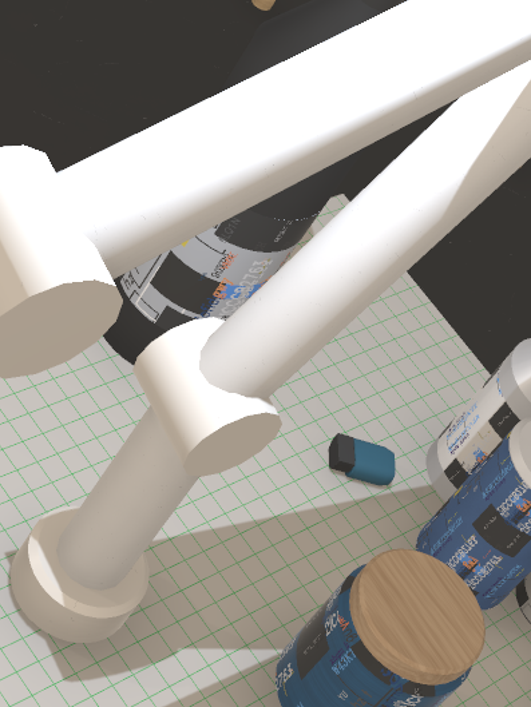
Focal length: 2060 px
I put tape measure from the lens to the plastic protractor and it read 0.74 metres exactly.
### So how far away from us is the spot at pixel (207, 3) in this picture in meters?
2.55 metres

